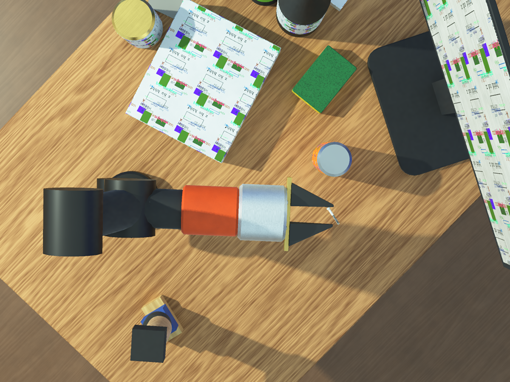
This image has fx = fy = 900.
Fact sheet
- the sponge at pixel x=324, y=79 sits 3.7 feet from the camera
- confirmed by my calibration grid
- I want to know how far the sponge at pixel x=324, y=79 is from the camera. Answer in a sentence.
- Along the camera's viewing axis, the sponge at pixel x=324, y=79 is 3.7 feet out.
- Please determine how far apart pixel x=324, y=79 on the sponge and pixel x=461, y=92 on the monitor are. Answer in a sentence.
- The Euclidean distance from pixel x=324, y=79 on the sponge to pixel x=461, y=92 on the monitor measures 0.7 feet.
